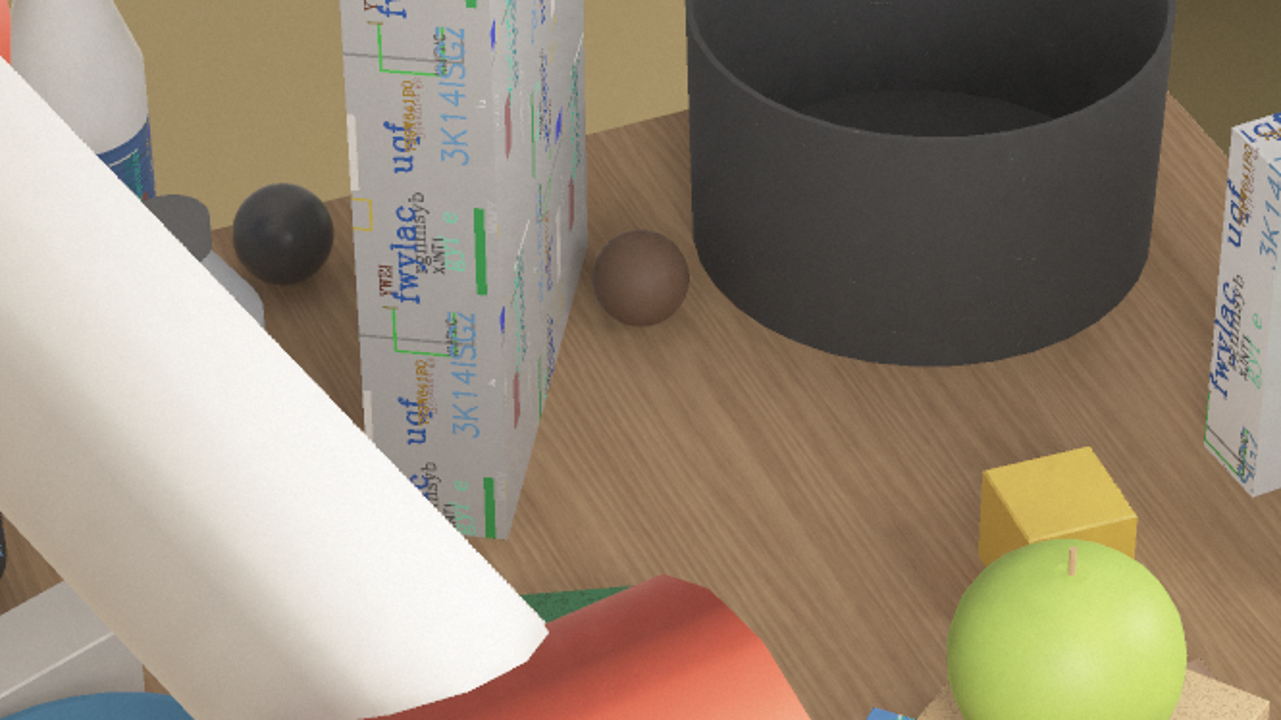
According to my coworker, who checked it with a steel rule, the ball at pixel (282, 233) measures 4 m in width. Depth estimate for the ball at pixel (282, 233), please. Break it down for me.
4 m can't be right, so I'll go by the picture.
Physical span ≈ 4.1 cm
Opposite edges: (232, 233), (332, 233)
Apparent span = 332 - 232 = 100 px
Focal length ≈ 4590 px
Depth = focal length · physical span / apparent span = 4590 · 4.1 / 100 = 188.2 cm
